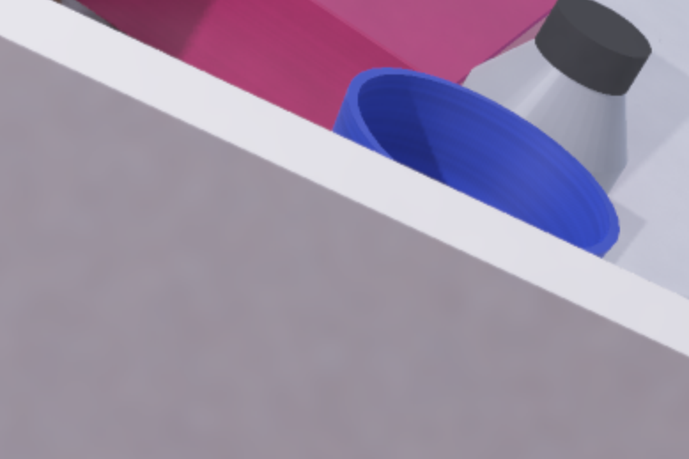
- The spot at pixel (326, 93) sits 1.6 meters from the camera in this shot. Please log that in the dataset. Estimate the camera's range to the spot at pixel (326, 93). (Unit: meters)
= 1.6
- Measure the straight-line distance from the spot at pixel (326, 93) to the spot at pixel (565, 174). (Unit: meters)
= 0.169
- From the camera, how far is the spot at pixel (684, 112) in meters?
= 1.864
